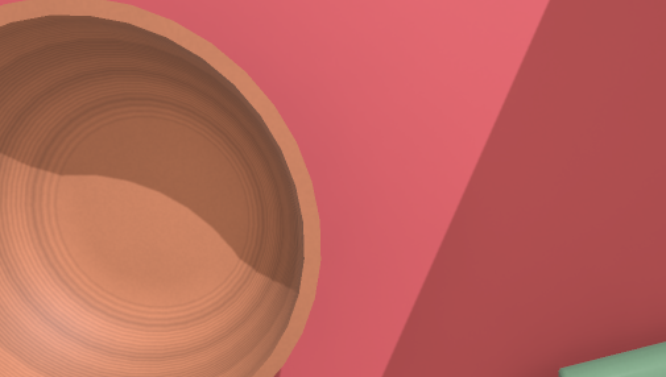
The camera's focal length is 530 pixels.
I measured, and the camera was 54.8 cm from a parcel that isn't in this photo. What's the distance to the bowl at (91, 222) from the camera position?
12.8 cm
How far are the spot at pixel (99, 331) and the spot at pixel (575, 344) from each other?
10.9 cm
